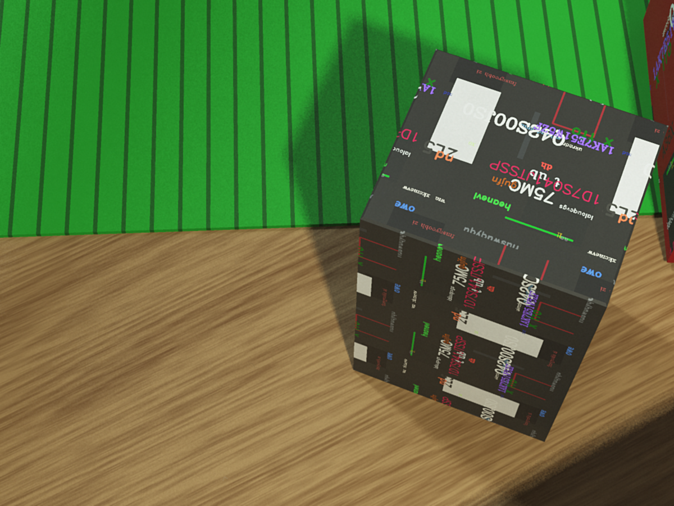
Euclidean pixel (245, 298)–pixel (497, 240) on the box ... 15.8 cm
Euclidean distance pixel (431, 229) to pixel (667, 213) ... 17.2 cm
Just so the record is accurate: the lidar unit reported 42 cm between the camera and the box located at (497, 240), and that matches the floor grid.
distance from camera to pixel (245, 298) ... 55.9 cm
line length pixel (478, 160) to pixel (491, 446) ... 14.6 cm
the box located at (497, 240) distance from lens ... 42 cm
